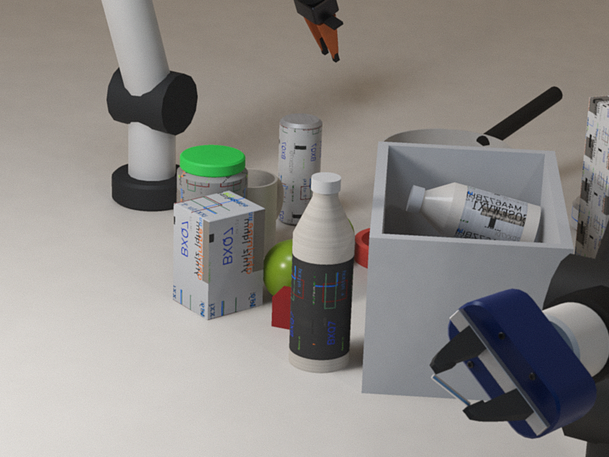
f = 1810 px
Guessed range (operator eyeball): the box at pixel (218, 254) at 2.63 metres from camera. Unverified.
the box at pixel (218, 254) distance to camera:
1.97 metres.
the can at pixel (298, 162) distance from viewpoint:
2.24 metres.
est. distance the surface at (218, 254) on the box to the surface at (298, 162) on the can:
0.3 metres.
